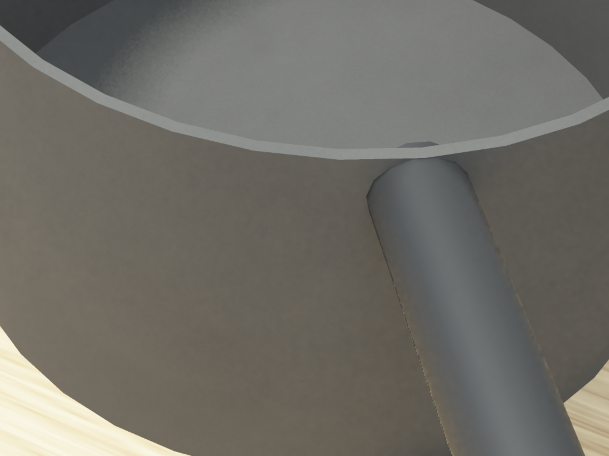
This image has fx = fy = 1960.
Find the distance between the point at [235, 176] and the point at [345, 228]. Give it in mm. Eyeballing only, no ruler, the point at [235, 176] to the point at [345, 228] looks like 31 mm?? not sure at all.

27

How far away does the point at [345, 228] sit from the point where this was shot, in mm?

413

